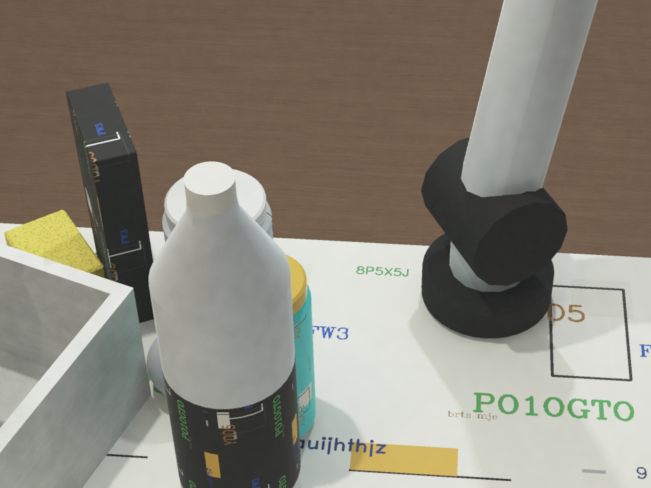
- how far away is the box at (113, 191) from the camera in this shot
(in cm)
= 102.5
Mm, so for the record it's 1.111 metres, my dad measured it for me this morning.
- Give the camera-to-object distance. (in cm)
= 111.1
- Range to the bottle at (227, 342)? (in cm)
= 88.3
